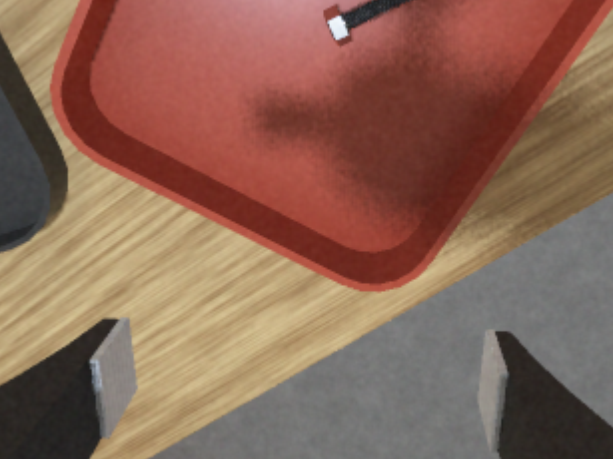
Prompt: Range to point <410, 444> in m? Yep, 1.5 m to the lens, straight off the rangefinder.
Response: Using the given value, 1.5 m.

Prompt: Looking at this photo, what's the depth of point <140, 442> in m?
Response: It's 0.52 m away.

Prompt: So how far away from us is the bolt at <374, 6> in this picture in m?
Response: It's 0.36 m away.

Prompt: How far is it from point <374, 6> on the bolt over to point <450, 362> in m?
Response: Straight line: 1.15 m.

